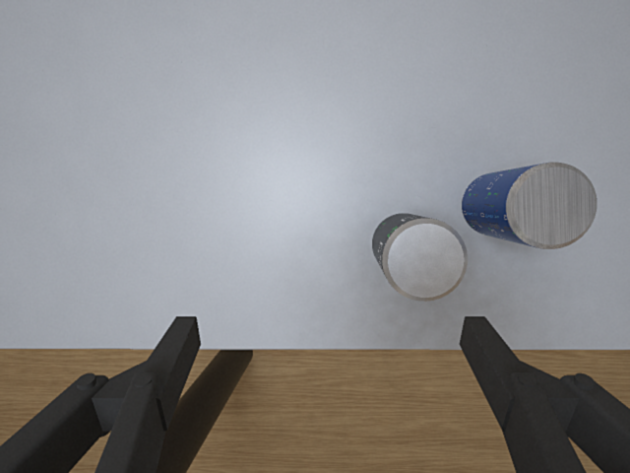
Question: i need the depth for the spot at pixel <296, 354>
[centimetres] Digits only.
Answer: 112.4

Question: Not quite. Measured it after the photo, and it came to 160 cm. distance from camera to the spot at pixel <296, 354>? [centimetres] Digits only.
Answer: 160

